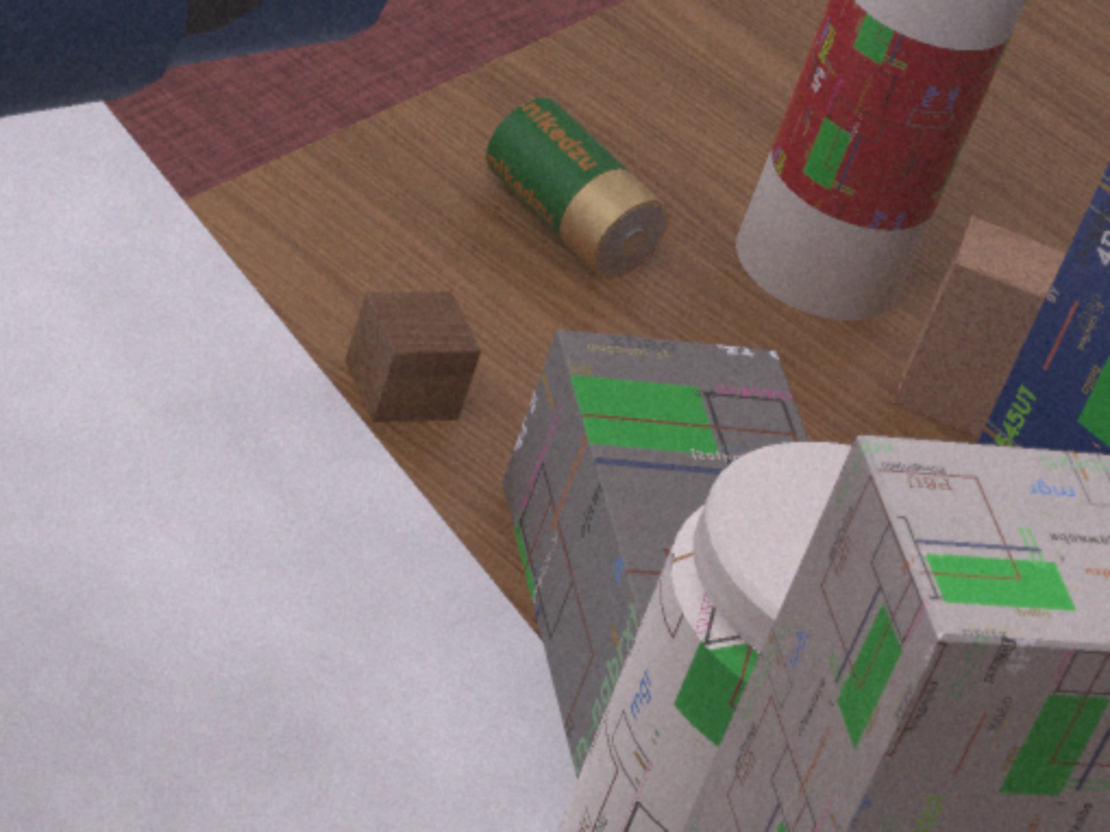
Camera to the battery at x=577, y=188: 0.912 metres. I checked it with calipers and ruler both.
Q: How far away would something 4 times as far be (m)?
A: 3.648
